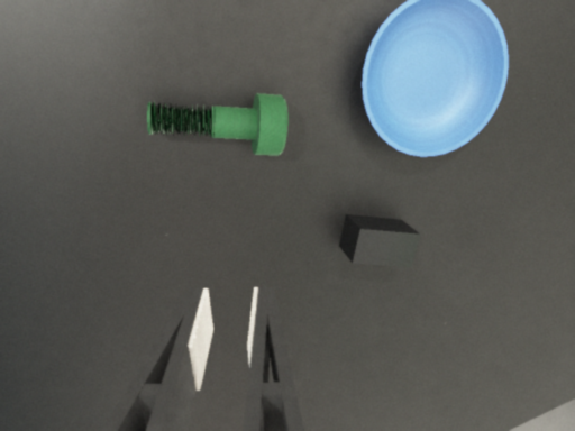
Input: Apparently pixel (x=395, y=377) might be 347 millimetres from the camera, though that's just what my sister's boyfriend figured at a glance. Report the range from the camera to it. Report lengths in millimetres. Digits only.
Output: 399
